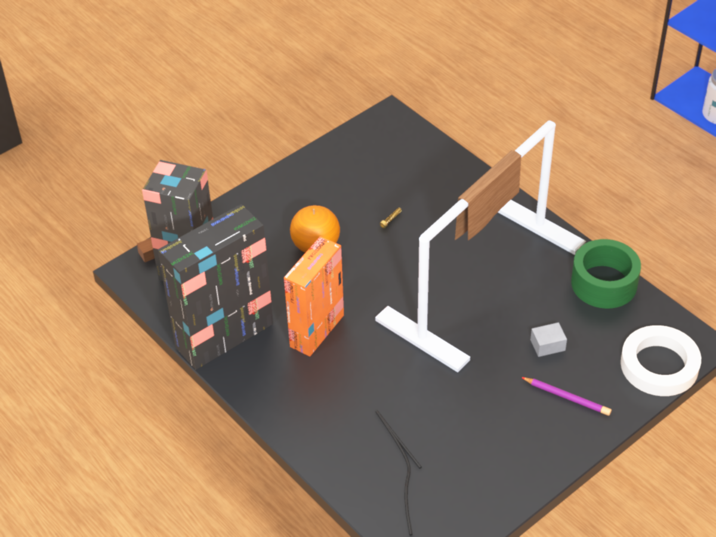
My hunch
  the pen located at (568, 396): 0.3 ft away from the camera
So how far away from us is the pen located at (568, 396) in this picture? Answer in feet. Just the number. 6.7
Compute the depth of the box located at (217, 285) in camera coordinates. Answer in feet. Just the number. 6.6
